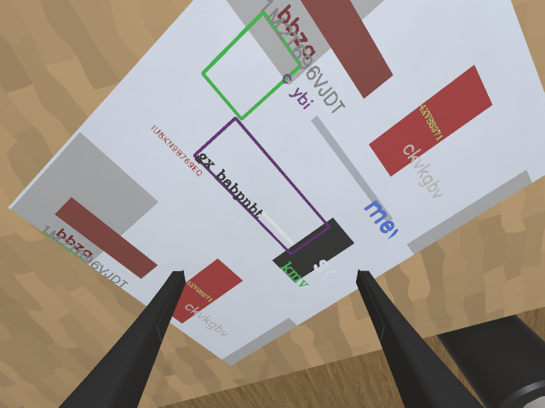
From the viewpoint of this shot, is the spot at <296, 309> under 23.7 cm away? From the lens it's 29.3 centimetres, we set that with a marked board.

Nope.

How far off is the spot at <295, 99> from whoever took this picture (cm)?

20.5 cm.

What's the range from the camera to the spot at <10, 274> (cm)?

26.4 cm.

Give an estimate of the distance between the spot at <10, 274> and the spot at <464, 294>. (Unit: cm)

46.9 cm.

